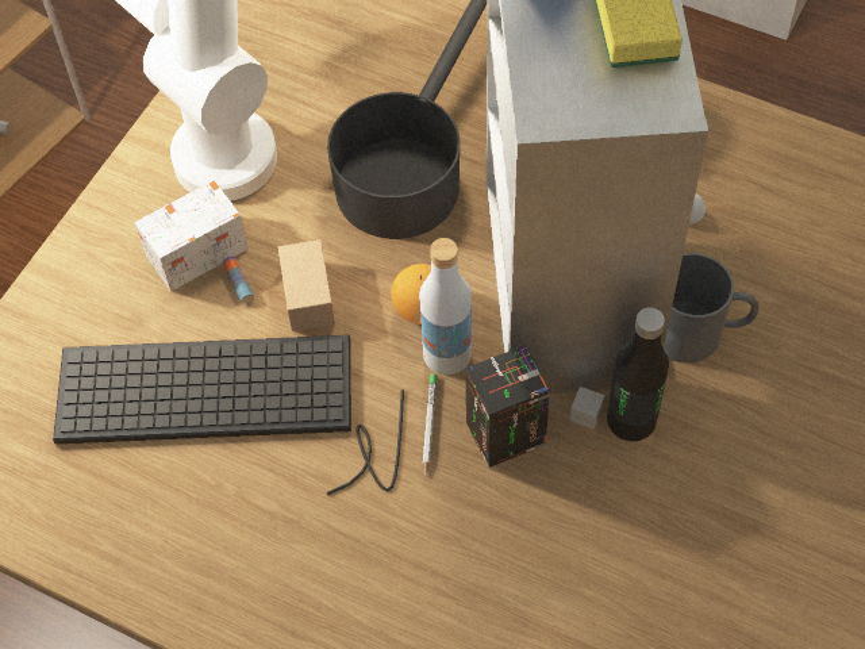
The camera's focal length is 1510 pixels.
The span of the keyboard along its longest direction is 0.36 metres.
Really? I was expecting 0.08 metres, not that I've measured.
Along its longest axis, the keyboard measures 0.36 metres.
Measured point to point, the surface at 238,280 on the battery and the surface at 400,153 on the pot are 0.29 metres apart.
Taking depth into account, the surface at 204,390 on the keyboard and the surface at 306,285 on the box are 0.18 metres apart.
